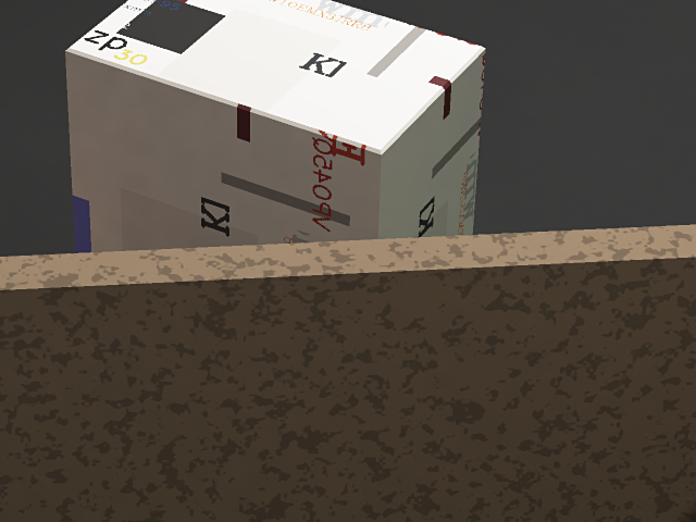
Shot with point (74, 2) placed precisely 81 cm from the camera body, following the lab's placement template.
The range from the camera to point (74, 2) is 81 cm.
